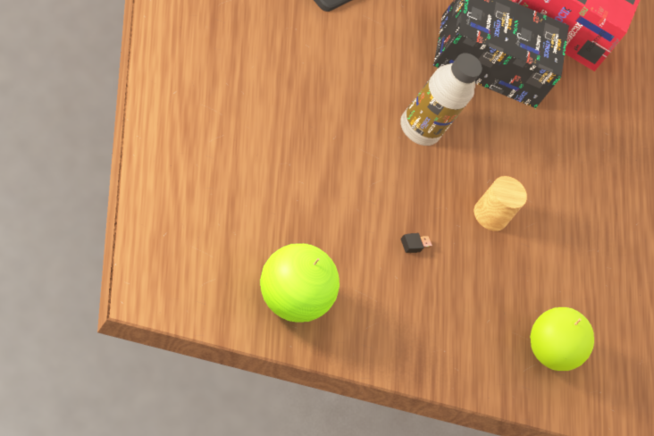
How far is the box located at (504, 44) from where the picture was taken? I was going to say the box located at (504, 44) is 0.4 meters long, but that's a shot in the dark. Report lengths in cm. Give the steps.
Physical size ≈ 14.4 cm
Endpoints: (442, 20), (561, 70)
Size in pixels = sqrt((561 - 442)^2 + (70 - 20)^2) = 129 px
Focal length ≈ 3550 px
Depth = focal length * physical size / size in pixels = 3550 * 14.4 / 129 = 396.3 cm
